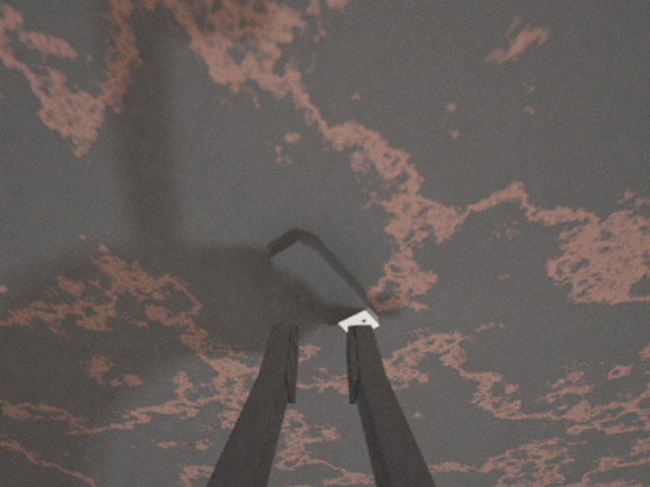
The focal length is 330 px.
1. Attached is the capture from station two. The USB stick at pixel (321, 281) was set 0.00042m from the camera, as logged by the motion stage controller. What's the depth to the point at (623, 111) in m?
0.085m.
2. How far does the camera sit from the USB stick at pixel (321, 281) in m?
Roughly 0.107m. The 0.00042m figure must have the wrong number or unit.
